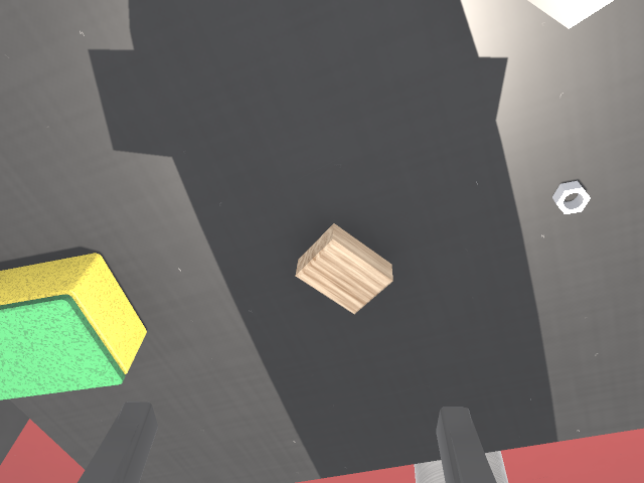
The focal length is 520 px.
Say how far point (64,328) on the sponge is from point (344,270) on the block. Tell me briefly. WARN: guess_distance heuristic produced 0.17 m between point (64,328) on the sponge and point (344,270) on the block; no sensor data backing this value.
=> Approximately 0.142 m.
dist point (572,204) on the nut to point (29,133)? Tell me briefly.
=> ~0.256 m
